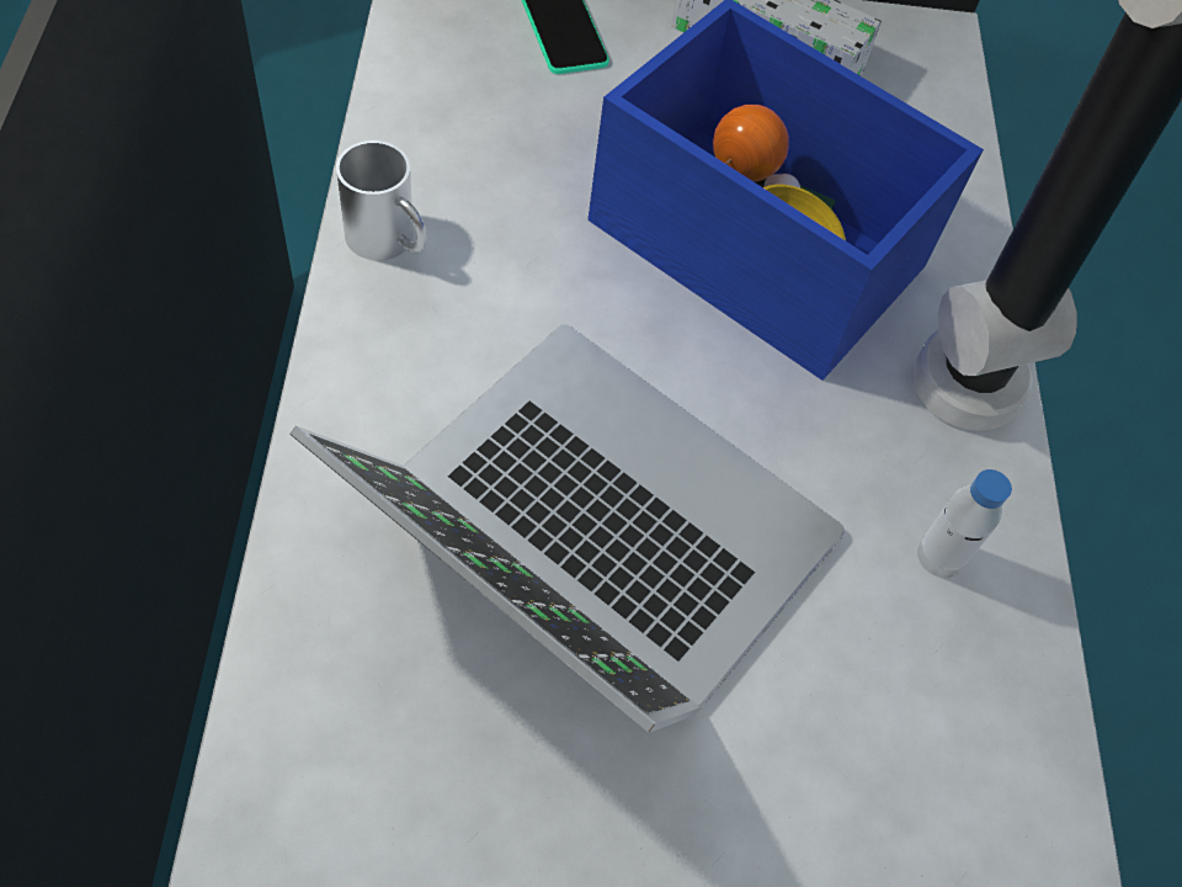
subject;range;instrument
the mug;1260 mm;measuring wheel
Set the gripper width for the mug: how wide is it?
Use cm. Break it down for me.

Depth = 126.0 cm, as given
Opposite edges: (342, 208), (410, 192)
Apparent size = sqrt((410 - 342)^2 + (208 - 192)^2) = 70 px
Focal length ≈ 1220 px
True size = depth * apparent size / focal length = 126.0 * 70 / 1220 = 7.2 cm
